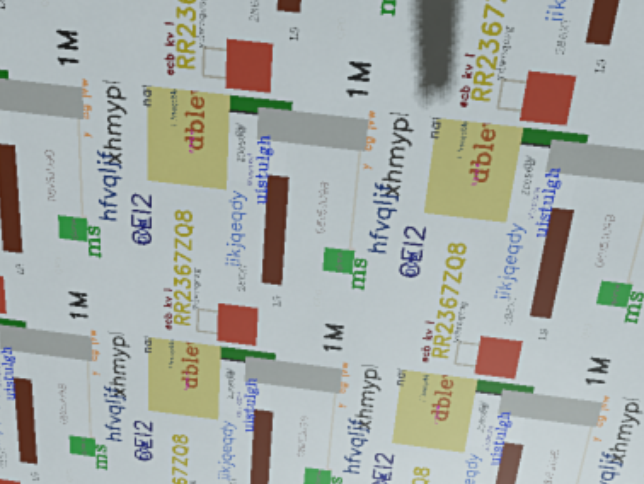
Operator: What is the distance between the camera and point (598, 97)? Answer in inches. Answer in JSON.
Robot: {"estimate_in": 5.9}
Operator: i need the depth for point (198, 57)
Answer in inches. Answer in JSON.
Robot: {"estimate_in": 6.1}
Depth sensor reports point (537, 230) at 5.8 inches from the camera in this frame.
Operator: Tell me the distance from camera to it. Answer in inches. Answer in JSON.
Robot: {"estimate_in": 5.8}
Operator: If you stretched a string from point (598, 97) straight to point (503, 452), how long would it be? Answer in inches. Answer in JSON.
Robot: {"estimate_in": 2.7}
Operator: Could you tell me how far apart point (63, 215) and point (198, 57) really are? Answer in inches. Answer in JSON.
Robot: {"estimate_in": 1.5}
